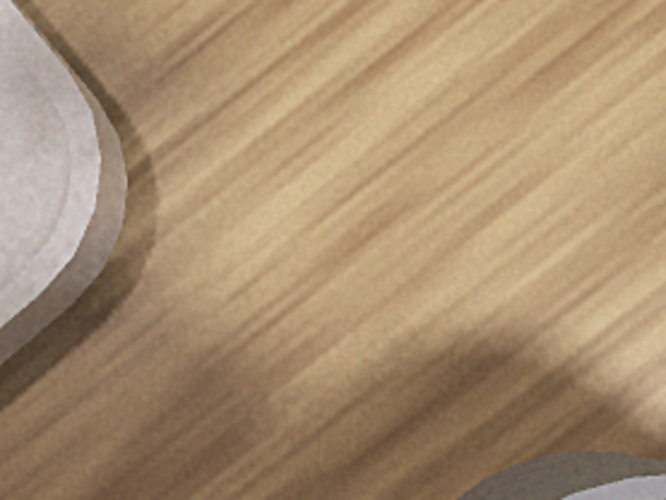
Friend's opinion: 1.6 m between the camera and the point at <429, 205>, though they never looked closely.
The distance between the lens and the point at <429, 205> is 0.221 m.
